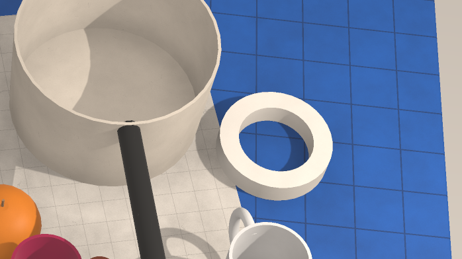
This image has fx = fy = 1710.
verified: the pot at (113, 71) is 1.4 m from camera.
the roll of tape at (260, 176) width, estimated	0.09 m.
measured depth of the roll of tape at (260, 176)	1.34 m.
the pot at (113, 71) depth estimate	1.4 m.
